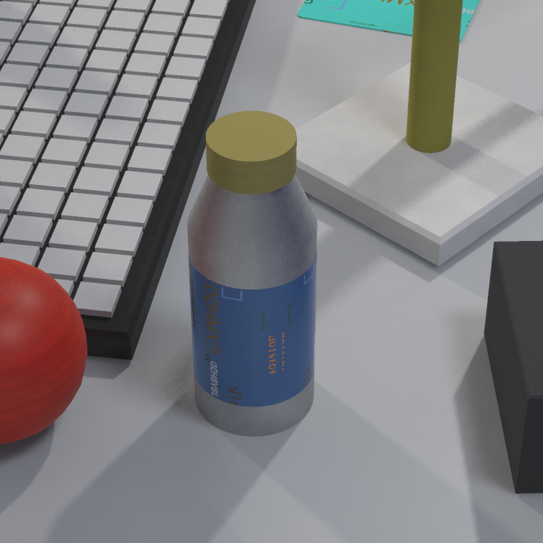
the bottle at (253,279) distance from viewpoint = 0.535 meters
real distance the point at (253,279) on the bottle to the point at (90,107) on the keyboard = 0.216 meters
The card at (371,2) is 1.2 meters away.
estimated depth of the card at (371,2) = 1.2 meters
